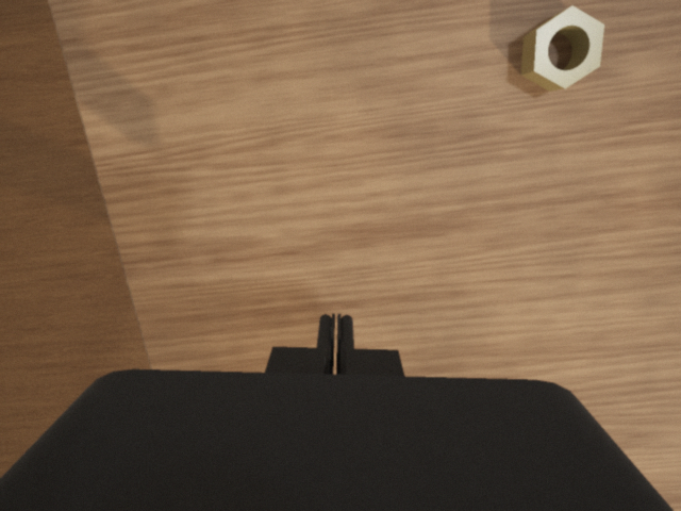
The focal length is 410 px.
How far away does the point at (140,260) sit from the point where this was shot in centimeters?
20.7
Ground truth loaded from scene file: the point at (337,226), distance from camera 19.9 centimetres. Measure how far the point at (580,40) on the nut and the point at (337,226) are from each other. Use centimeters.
12.6
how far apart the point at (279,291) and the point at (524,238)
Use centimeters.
12.3
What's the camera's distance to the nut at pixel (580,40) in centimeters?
16.7
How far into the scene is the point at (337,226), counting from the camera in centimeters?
19.9
